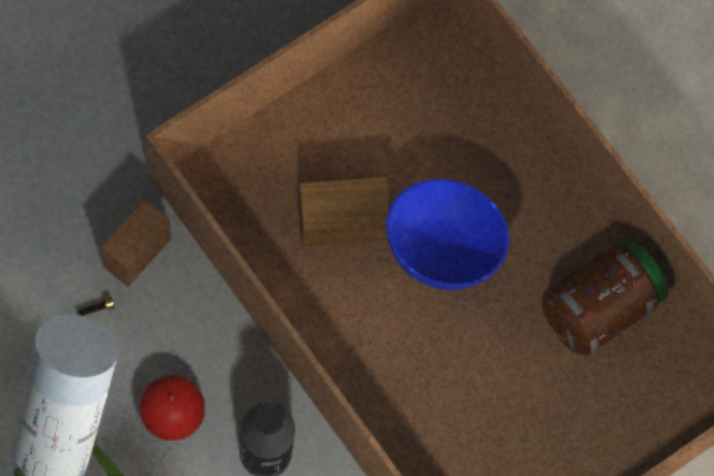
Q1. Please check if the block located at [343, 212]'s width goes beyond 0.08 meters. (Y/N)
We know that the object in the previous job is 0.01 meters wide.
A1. N

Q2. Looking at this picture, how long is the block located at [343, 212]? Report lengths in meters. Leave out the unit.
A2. 0.1

